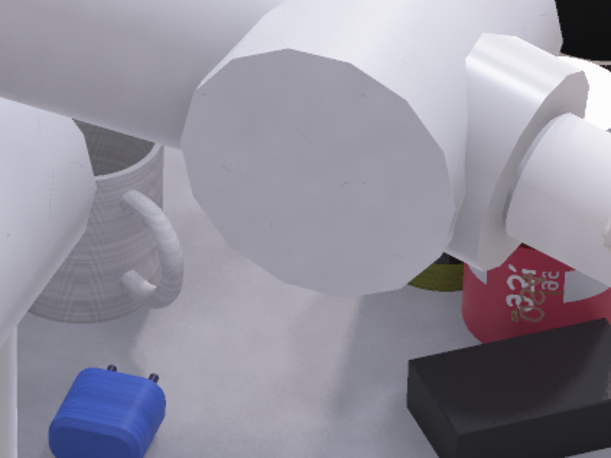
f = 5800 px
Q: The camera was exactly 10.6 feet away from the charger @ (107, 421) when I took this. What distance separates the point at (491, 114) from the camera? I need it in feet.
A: 9.3 feet
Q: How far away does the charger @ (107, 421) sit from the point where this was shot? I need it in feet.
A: 10.6 feet
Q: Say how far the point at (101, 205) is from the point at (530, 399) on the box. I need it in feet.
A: 0.9 feet
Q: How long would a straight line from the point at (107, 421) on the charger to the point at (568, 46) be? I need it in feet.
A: 1.4 feet
